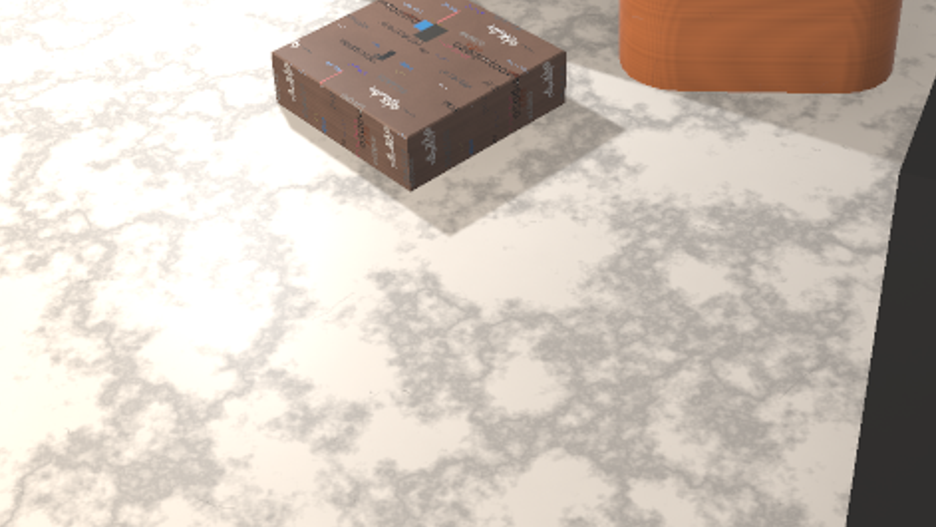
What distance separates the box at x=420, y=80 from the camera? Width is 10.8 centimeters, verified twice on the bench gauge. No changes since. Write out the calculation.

Actual span ≈ 10.8 cm, as given
Edges: (322, 133), (512, 24)
Span in pixels = sqrt((512 - 322)^2 + (133 - 24)^2) = 219 px
Focal length ≈ 1570 px
Distance from the camera = focal length * actual span / span in pixels = 1570 * 10.8 / 219 = 77.4 cm
